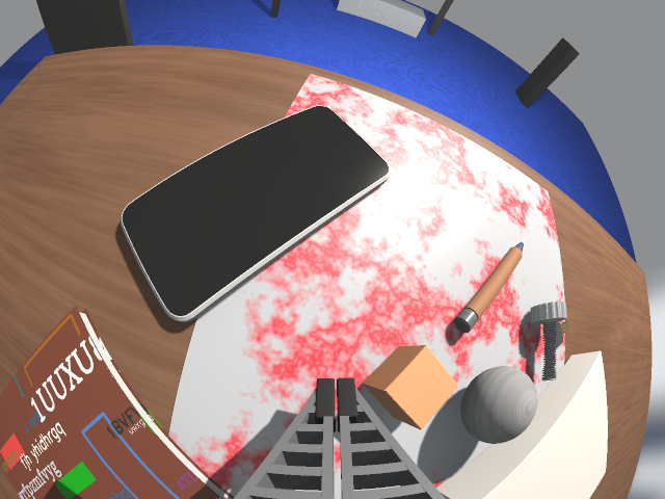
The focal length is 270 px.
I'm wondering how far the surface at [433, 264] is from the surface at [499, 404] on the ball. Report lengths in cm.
8.6
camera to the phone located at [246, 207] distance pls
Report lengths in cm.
12.2
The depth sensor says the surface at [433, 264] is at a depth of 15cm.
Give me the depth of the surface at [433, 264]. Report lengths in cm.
15
